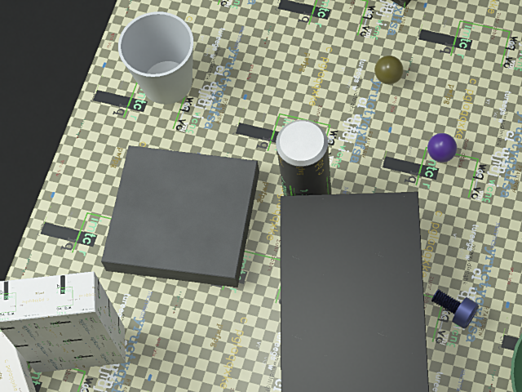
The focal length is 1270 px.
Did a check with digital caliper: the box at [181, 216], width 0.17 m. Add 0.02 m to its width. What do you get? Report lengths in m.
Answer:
0.19 m
